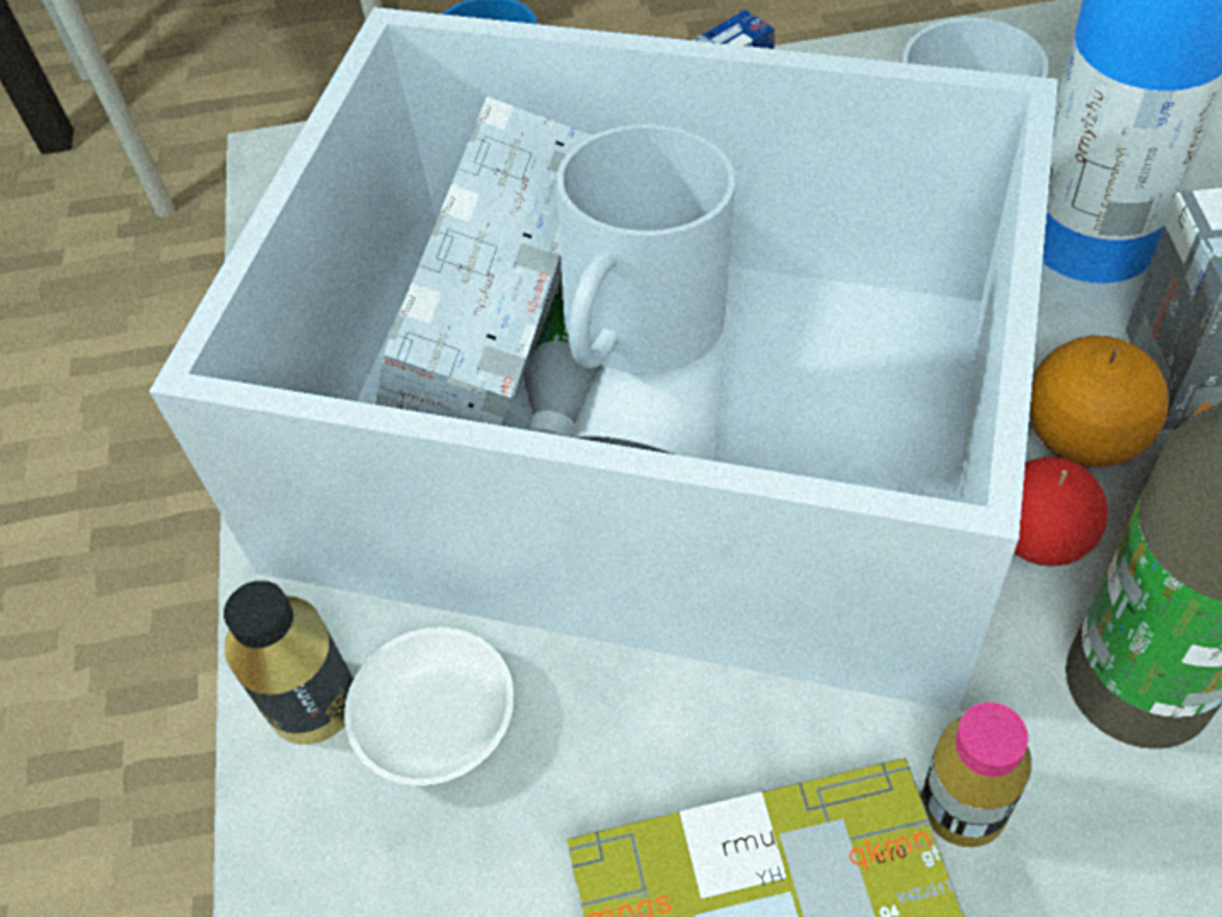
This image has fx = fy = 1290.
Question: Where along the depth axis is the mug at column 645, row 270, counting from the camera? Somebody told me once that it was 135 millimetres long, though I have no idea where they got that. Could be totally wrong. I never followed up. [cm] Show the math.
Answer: Real size: about 12.7 cm
Opposite edges: (645, 125), (645, 372)
Size in pixels = 372 - 125 = 247 px
Depth = focal length * real size / size in pixels = 1290 * 12.7 / 247 = 66.3 cm
